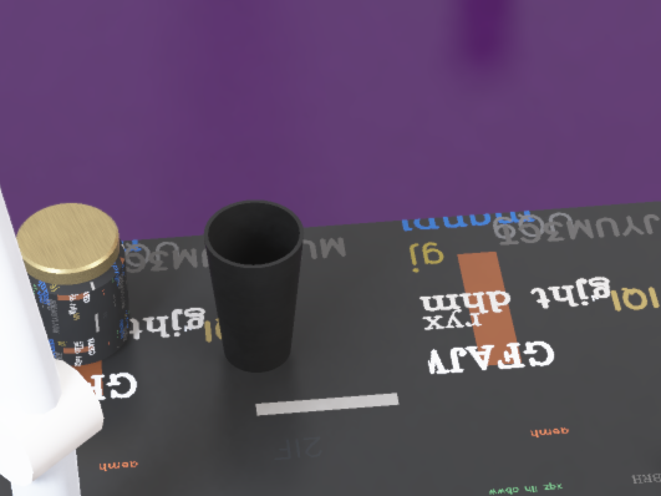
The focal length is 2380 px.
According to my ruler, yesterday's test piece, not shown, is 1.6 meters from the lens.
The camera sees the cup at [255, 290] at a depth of 1.6 meters.
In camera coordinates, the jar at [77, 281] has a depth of 1.7 meters.
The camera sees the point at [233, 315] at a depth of 1.7 meters.
